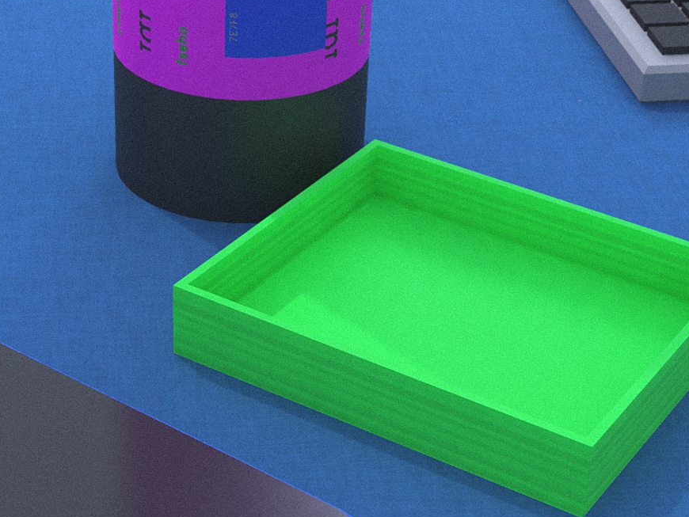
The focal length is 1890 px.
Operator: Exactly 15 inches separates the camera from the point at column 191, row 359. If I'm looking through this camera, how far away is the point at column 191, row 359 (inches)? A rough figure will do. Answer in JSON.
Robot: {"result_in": 15}
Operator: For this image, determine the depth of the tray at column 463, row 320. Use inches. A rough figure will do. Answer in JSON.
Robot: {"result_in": 16}
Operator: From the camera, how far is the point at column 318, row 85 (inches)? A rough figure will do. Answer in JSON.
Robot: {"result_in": 16}
